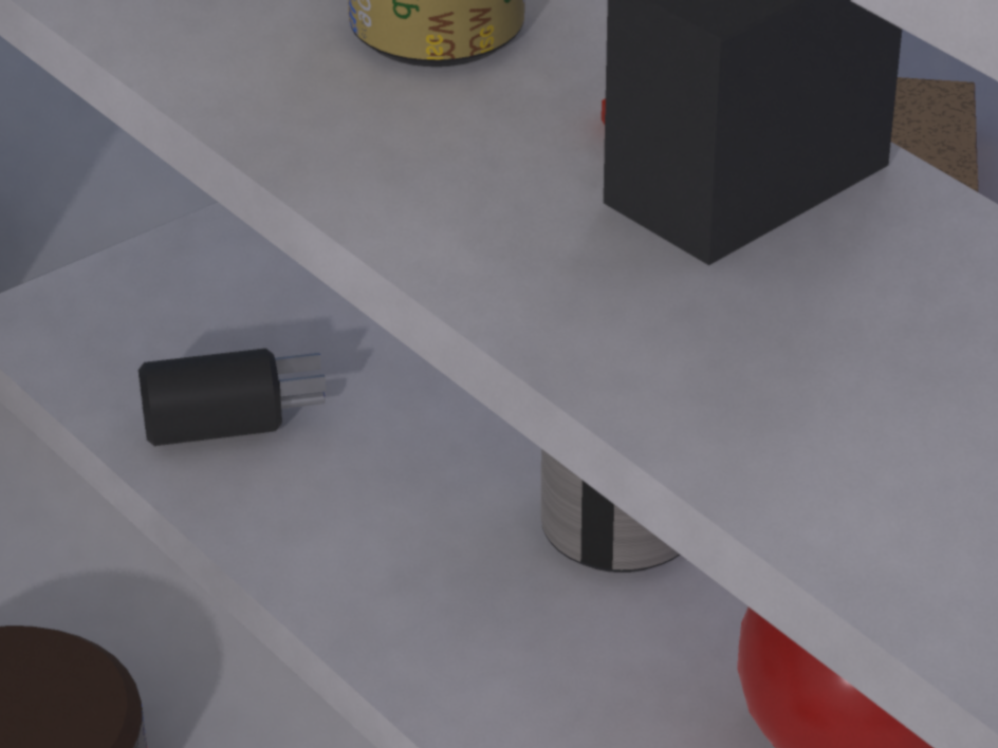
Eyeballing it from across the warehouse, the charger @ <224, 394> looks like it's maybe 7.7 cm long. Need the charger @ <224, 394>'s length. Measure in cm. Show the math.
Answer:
Distance ~ 90.1 cm
Edge pixels: (141, 404), (324, 383)
Apparent size = sqrt((324 - 141)**2 + (404 - 383)**2) = 184 px
Focal length ~ 2640 px
True size = distance * apparent size / focal length = 90.1 * 184 / 2640 = 6.3 cm
